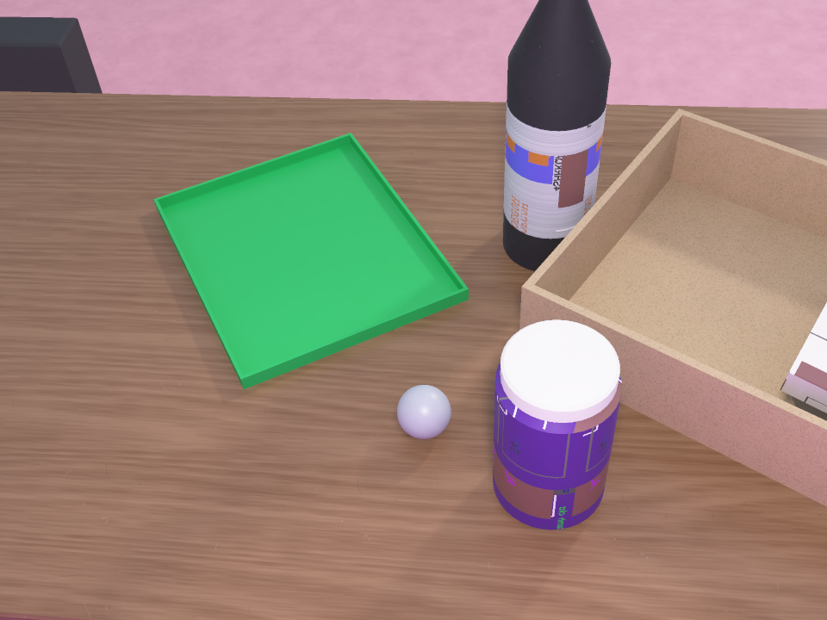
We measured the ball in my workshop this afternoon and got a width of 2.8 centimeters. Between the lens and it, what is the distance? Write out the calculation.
True size = 2.8 cm (as stated)
Edges: (397, 412), (450, 412)
Apparent size = 450 - 397 = 53 px
Focal length ≈ 990 px
Depth = focal length · true size / apparent size = 990 · 2.8 / 53 = 52.3 cm
